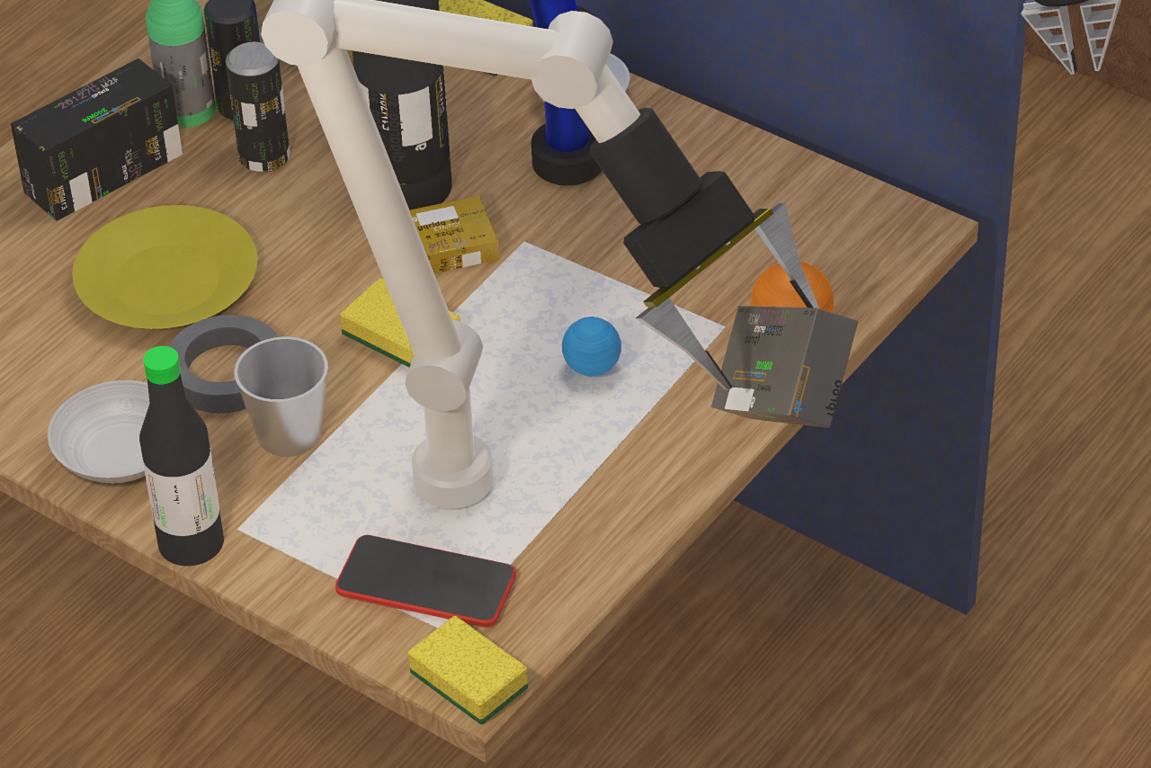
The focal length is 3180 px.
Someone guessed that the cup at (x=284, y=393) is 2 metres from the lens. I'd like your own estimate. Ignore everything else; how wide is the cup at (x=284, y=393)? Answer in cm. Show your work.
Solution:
Depth ≈ 291.2 cm
Edges: (242, 397), (325, 397)
Apparent size = 325 - 242 = 83 px
True size = depth · apparent size / focal length = 291.2 · 83 / 3180 = 7.6 cm
